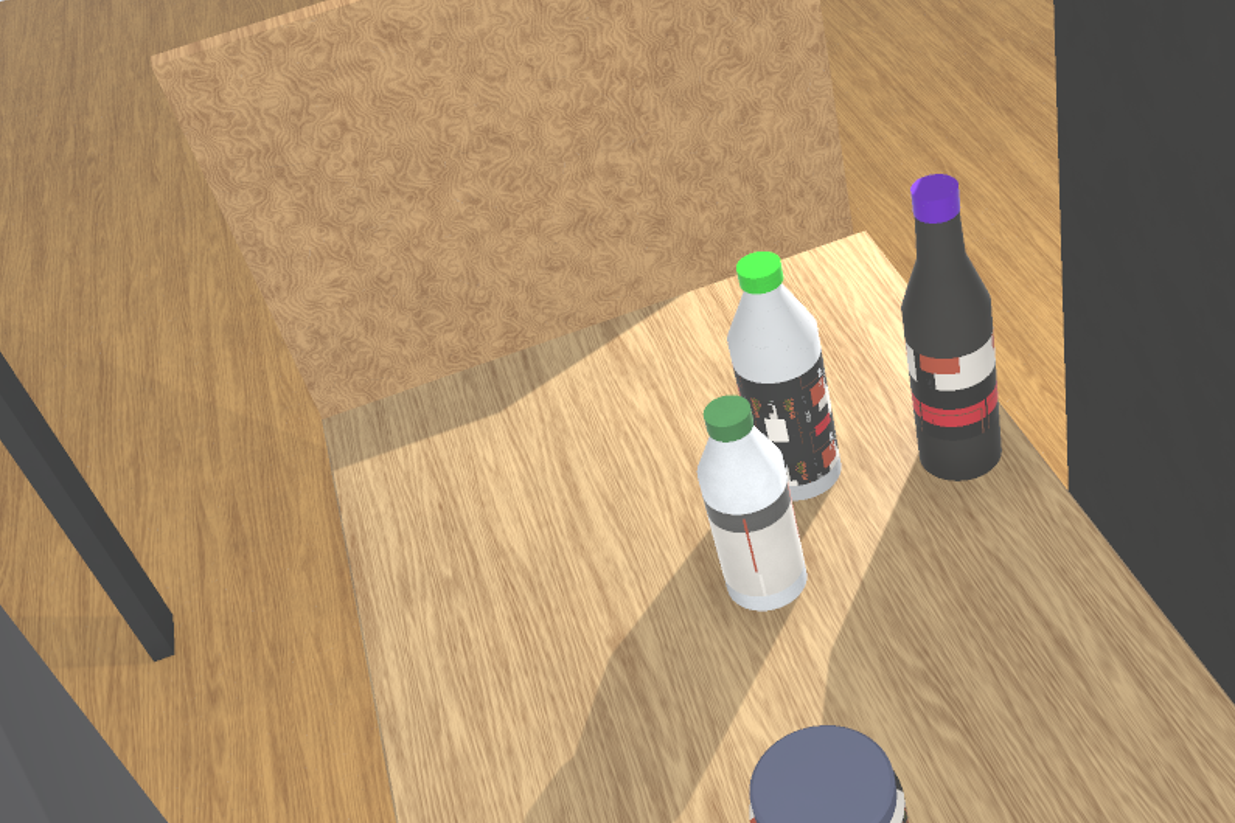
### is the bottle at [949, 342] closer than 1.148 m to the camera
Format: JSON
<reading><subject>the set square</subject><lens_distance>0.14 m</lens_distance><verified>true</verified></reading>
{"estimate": true}

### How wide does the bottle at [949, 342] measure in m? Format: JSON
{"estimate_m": 0.057}

